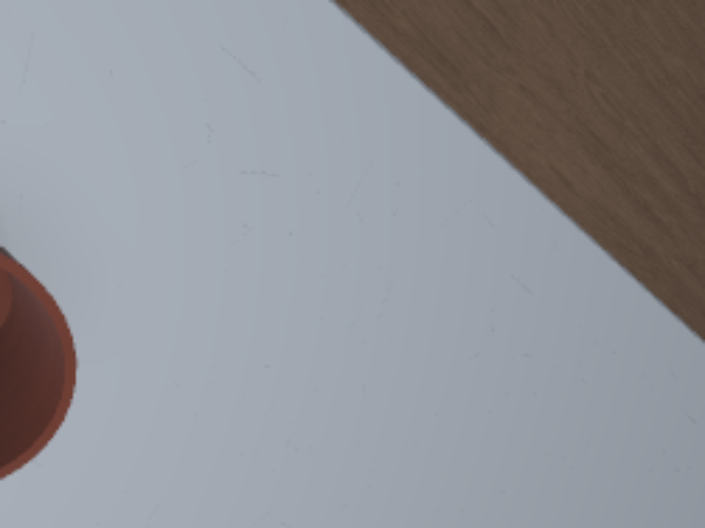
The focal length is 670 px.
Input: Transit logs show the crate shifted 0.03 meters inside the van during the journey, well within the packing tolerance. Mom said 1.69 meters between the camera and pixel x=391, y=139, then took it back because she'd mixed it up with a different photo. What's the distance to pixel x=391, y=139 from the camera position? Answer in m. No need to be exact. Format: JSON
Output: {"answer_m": 0.29}
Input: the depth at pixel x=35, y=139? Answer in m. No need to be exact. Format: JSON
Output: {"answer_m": 0.22}
